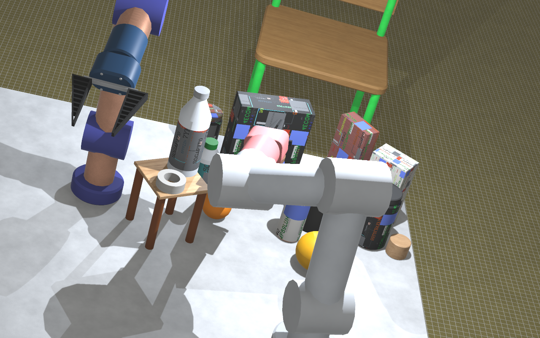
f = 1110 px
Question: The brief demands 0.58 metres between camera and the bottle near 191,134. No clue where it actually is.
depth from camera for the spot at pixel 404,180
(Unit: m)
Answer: 2.37 metres

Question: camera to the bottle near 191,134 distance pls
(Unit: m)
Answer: 2.12 metres

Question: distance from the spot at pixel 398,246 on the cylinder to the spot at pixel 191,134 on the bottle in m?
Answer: 0.53 metres

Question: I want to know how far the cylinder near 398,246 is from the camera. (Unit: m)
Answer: 2.35 metres

